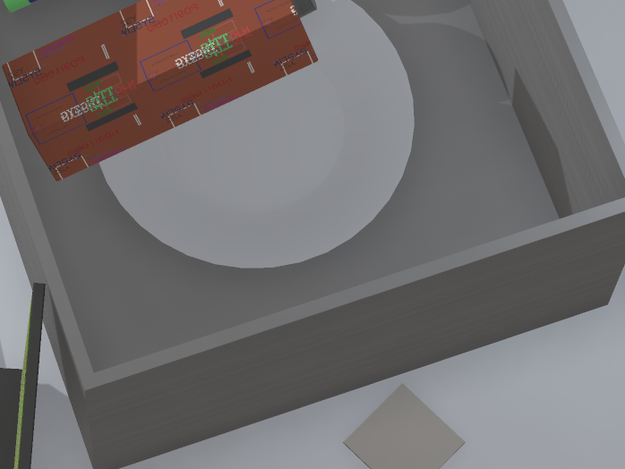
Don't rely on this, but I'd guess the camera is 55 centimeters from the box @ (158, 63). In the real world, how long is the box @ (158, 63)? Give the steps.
Distance from the camera ≈ 207.5 cm
Edge pixels: (24, 125), (292, 1)
Apparent size = √((292 - 24)² + (125 - 1)²) = 295 px
Focal length ≈ 2920 px
Actual size = distance from the camera × apparent size / focal length = 207.5 × 295 / 2920 = 21.0 cm
